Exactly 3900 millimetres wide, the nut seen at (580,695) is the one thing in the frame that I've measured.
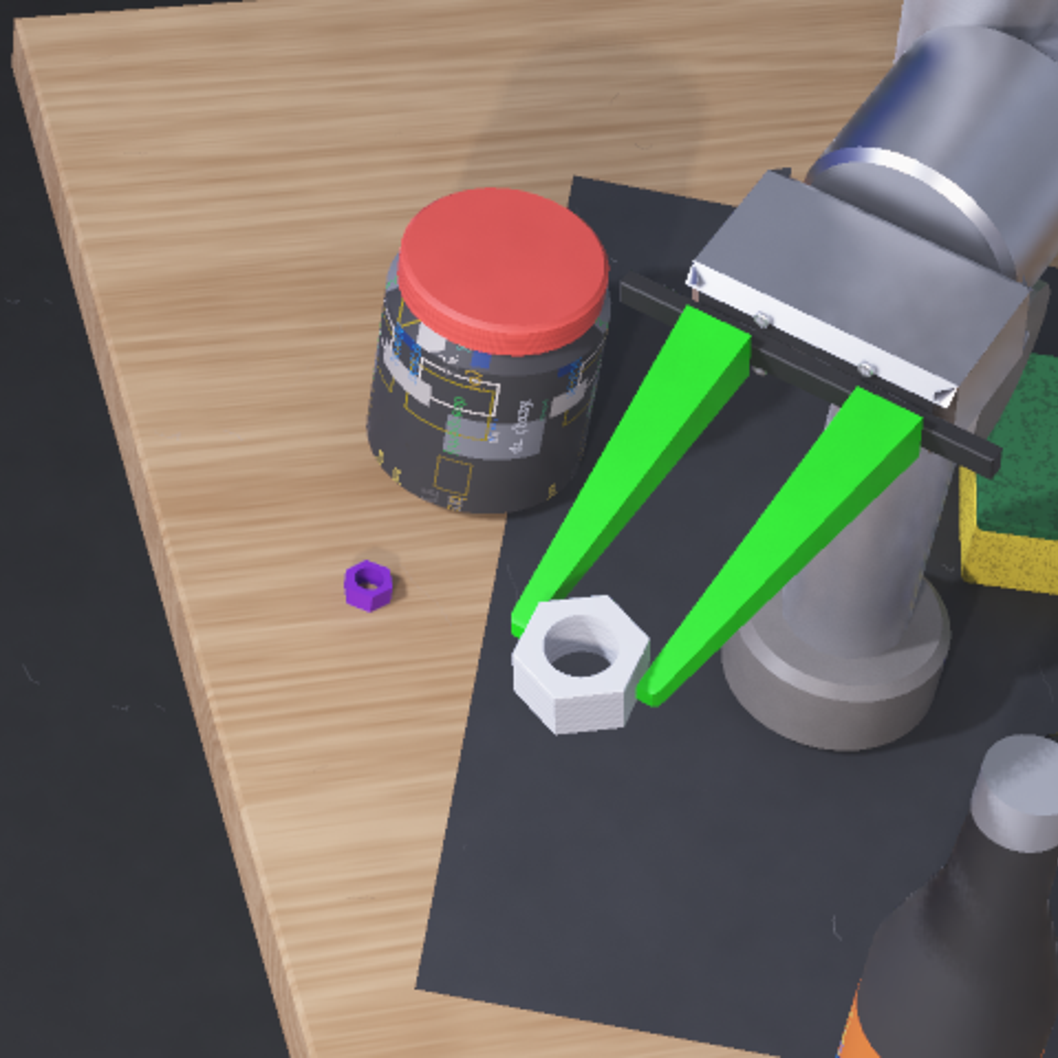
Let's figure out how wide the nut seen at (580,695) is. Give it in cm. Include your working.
3900 millimetres can't be right, so I'll go by the picture.
Depth: about 109.4 cm
Endpoints: (514, 664), (649, 664)
Size in the image = 649 - 514 = 135 px
Focal length: about 4110 px
Real size = depth * size in the image / focal length = 109.4 * 135 / 4110 = 3.6 cm
